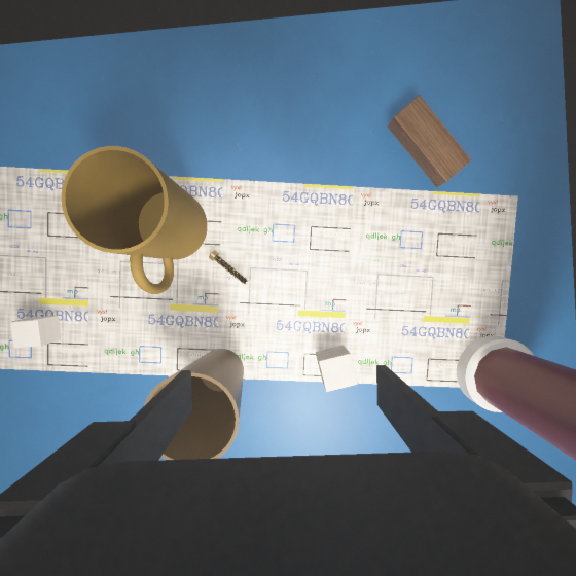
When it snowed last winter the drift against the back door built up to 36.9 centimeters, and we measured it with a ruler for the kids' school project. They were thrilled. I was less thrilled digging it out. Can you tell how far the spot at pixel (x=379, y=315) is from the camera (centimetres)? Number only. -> 33.6
